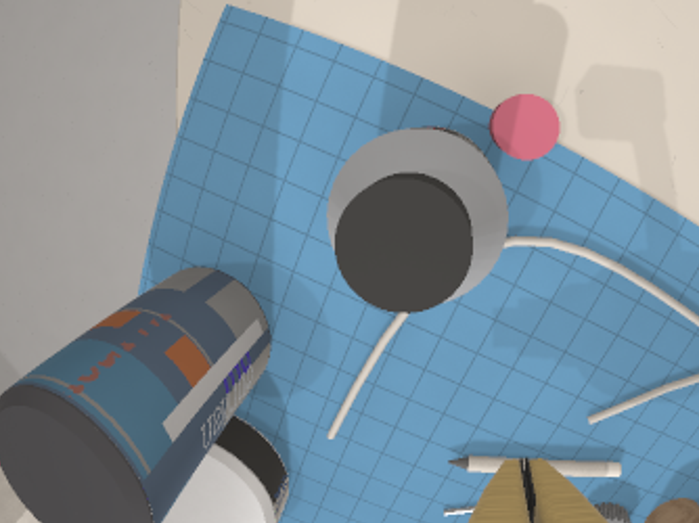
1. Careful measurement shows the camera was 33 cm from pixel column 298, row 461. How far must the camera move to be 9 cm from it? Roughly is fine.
24 cm.
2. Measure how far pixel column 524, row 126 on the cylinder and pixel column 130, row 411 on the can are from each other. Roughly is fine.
20 cm.
